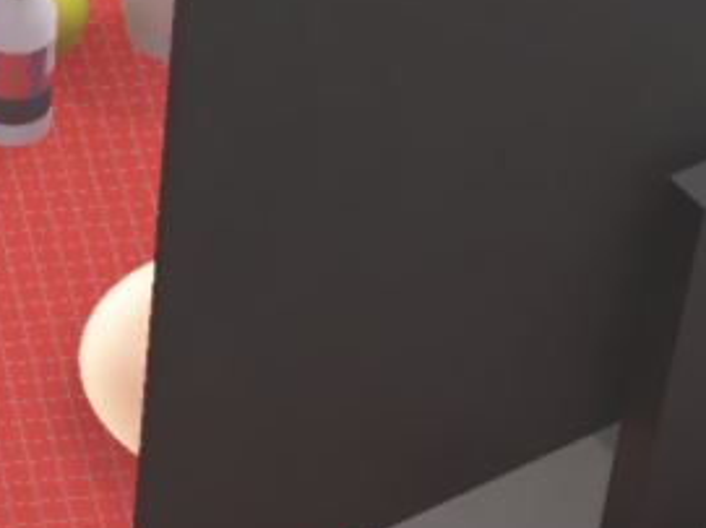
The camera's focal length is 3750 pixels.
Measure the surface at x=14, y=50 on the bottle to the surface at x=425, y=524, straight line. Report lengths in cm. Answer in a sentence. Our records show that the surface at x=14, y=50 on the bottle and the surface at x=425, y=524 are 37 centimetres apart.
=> I get 37 centimetres.
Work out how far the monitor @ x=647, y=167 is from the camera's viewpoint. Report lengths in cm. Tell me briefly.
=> 170 centimetres from the camera.
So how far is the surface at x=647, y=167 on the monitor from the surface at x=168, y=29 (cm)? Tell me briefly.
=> Straight line: 53 centimetres.
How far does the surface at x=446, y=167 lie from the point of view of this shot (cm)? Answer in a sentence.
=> The depth is 160 centimetres.
